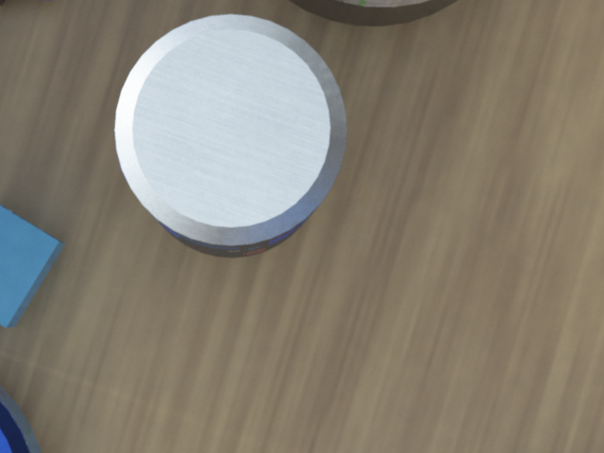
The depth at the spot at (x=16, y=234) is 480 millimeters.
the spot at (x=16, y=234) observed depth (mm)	480
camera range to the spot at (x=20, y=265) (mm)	480
